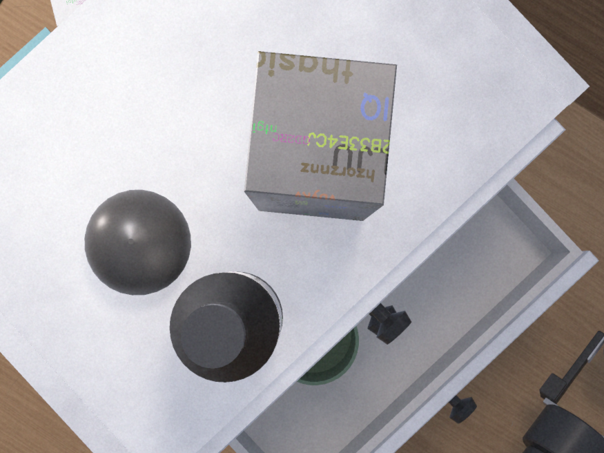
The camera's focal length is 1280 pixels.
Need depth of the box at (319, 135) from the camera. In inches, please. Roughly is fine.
The box at (319, 135) sits about 25 inches away.
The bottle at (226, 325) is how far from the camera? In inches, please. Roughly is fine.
The bottle at (226, 325) sits about 24 inches away.
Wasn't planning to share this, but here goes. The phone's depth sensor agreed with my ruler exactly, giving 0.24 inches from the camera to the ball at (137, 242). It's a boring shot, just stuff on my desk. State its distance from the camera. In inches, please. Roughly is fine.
It looks closer to 30 inches, so I'd double-check that 0.24 inches.
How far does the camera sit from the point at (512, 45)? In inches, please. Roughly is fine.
Depth: 33 inches.
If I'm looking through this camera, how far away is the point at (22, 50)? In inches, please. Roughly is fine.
59 inches from the camera.
